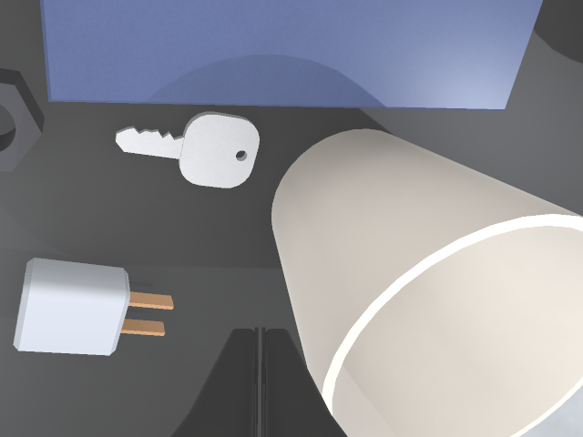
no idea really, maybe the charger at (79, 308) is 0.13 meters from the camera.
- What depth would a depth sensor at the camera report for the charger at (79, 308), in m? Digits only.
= 0.17
